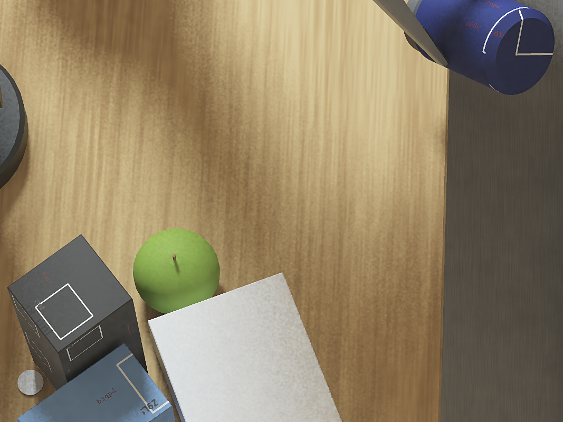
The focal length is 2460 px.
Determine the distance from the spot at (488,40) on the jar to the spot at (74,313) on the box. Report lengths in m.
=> 0.39
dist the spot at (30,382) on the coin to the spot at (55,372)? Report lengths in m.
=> 0.1
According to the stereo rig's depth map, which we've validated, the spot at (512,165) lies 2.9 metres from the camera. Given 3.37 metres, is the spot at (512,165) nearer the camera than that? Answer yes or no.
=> yes
